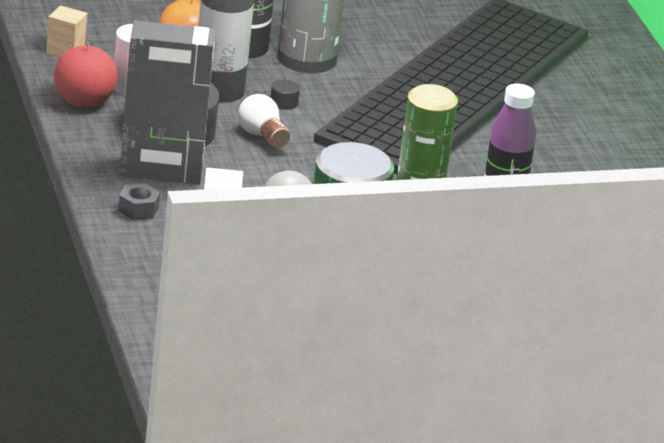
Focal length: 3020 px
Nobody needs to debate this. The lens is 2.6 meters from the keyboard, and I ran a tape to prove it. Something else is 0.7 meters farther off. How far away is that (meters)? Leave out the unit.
3.3

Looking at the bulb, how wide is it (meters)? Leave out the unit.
0.03

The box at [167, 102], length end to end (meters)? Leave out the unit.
0.13

